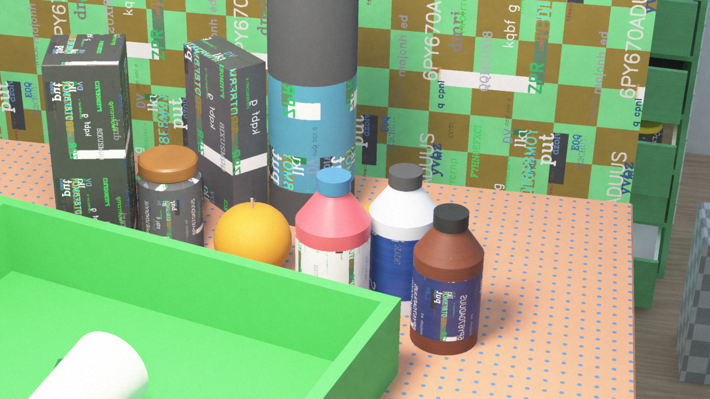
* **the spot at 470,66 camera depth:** 151.6 centimetres
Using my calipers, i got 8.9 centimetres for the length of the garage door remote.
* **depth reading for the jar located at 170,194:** 117.2 centimetres
